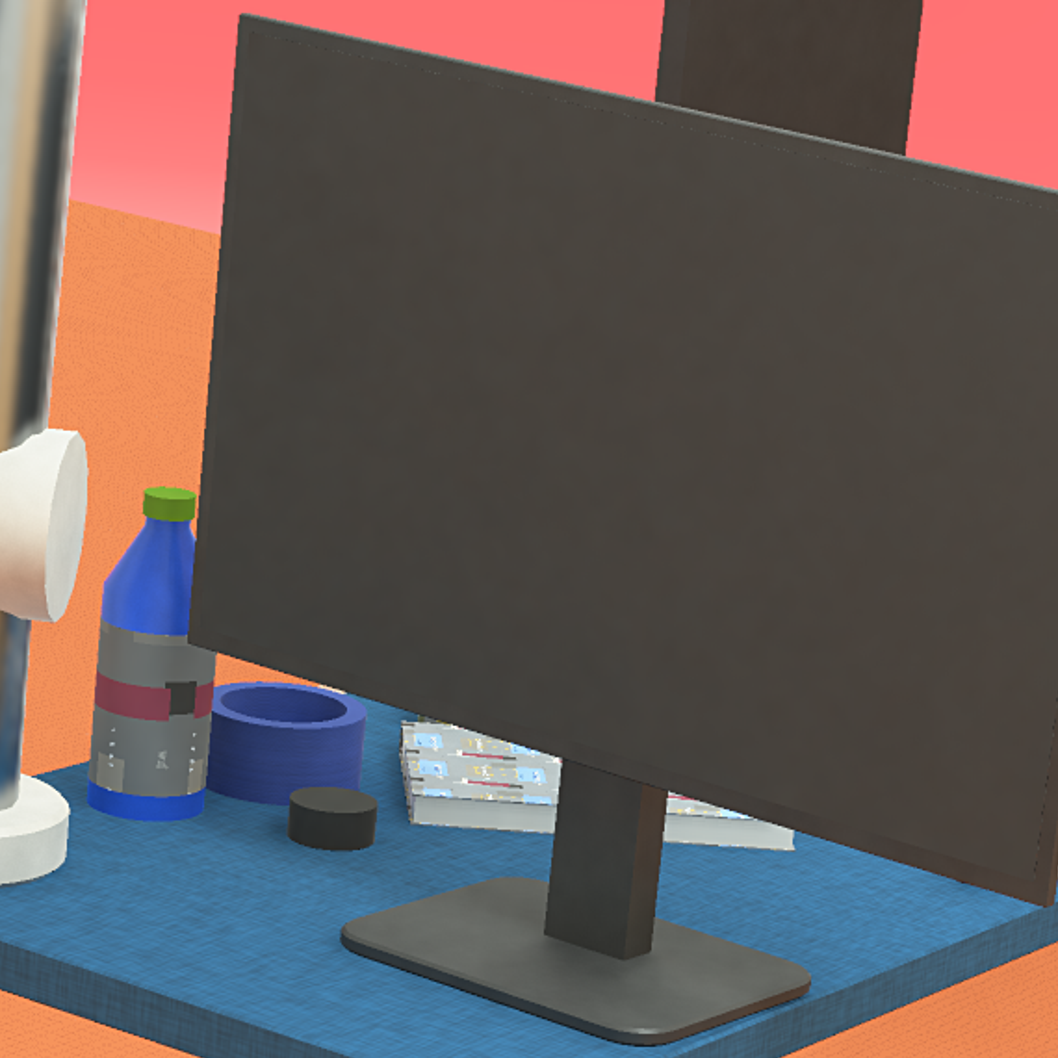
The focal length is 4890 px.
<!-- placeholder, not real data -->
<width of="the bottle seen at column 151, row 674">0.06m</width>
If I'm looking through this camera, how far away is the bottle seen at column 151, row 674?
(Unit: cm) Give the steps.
Physical size ~ 6.7 cm
Edges: (99, 649), (216, 658)
Size in pixels = sqrt((216 - 99)**2 + (658 - 649)**2) = 117 px
Depth = focal length * physical size / size in pixels = 4890 * 6.7 / 117 = 280.0 cm
